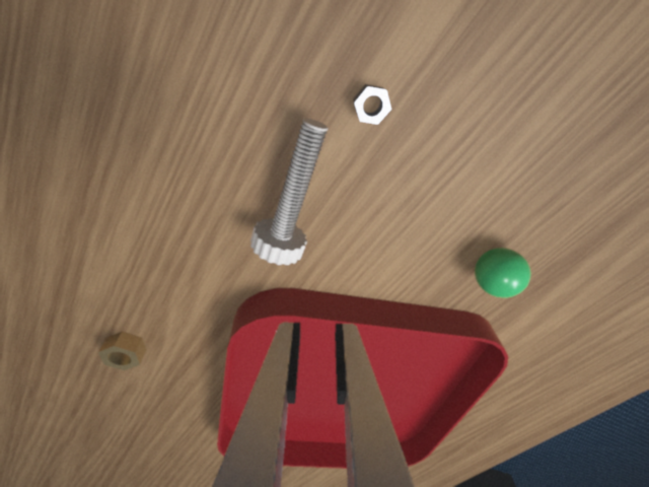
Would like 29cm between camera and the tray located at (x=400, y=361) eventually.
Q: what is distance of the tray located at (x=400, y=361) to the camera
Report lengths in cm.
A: 36cm
